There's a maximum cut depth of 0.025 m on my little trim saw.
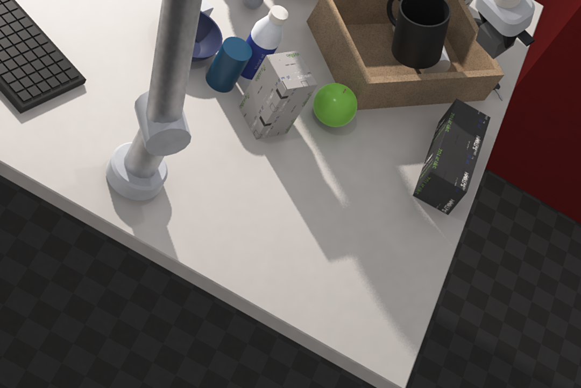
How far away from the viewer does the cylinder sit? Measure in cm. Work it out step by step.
True size ≈ 9.6 cm
Opposite edges: (214, 89), (242, 39)
Apparent size = √((242 - 214)² + (89 - 39)²) = 57 px
Focal length ≈ 1420 px
Distance = focal length × true size / apparent size = 1420 × 9.6 / 57 = 239.2 cm
